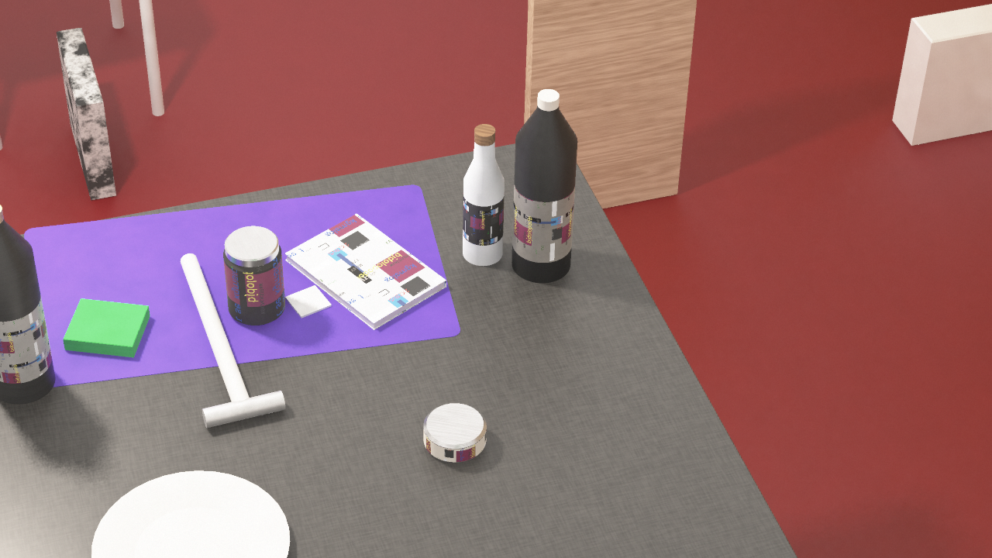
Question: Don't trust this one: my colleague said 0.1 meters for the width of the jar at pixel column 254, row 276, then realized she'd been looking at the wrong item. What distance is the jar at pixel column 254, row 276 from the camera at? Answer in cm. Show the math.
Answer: Actual size ~ 8.0 cm
Edges: (225, 277), (282, 273)
Size in pixels = sqrt((282 - 225)**2 + (277 - 273)**2) = 57 px
Focal length ~ 2020 px
Depth = focal length * actual size / size in pixels = 2020 * 8.0 / 57 = 283.5 cm
